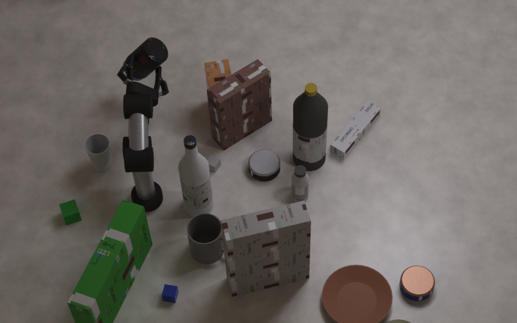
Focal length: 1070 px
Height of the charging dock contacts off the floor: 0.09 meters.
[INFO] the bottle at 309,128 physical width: 0.09 meters
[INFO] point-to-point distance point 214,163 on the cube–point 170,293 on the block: 0.39 meters
